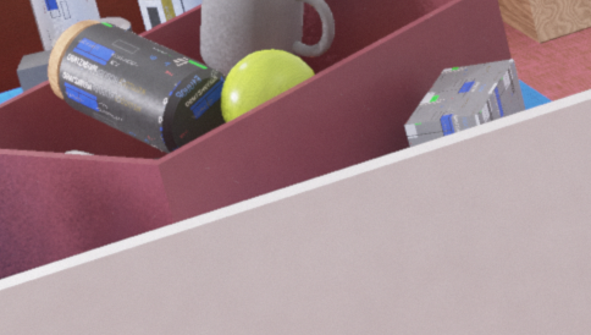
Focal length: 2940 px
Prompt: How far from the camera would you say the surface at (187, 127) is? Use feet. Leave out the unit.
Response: 7.7

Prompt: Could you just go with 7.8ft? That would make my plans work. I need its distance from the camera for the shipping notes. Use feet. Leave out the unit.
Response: 7.7

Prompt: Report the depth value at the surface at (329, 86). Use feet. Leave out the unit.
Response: 7.6

